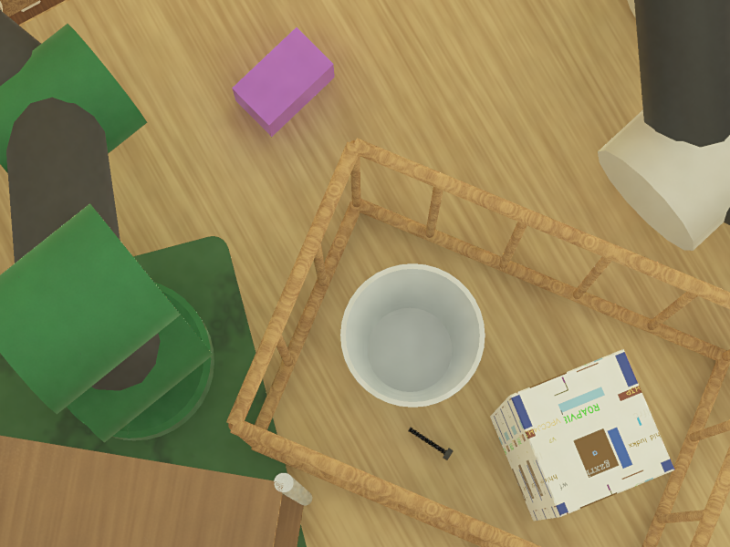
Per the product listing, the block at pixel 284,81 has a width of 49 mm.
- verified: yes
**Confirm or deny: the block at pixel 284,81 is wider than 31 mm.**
yes

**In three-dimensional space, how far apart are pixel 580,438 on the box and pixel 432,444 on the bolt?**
around 228 mm

